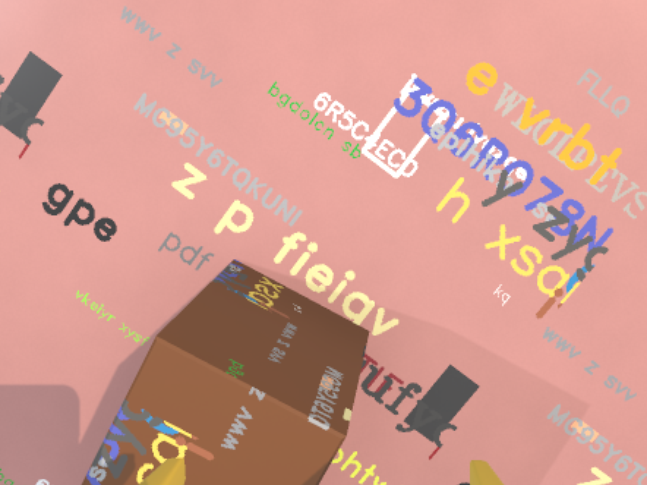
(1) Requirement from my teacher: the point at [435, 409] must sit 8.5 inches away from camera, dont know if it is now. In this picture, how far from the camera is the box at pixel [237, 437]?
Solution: 8 inches
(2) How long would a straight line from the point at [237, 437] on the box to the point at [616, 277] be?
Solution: 5.5 inches
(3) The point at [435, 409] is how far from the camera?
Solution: 11.2 inches
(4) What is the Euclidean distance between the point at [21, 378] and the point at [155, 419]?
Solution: 4.6 inches
